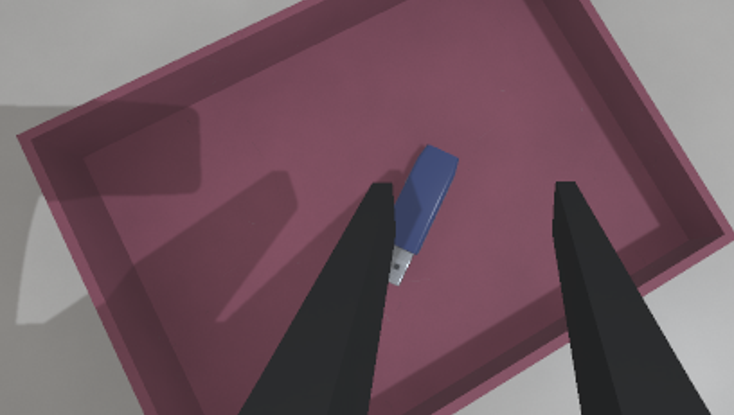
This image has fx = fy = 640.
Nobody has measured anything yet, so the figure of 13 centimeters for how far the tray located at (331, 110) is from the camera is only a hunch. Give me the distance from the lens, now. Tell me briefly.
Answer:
The distance between the lens and the tray located at (331, 110) is 23.6 centimeters.
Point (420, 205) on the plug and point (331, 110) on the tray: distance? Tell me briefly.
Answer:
Point (420, 205) on the plug and point (331, 110) on the tray are 4.8 centimeters apart.
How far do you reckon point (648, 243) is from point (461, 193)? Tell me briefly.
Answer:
In the real scene, point (648, 243) and point (461, 193) are separated by 7 centimeters, point to point.
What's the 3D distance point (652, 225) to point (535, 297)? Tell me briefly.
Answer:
Taking depth into account, point (652, 225) and point (535, 297) are 5 centimeters apart.
